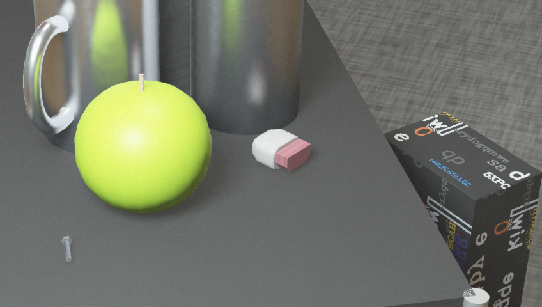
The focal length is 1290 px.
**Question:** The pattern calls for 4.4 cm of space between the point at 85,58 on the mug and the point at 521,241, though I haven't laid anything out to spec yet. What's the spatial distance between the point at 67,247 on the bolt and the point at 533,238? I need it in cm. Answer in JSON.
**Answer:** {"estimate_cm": 51.4}

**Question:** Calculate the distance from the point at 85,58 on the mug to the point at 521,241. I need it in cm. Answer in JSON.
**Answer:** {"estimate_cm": 33.1}

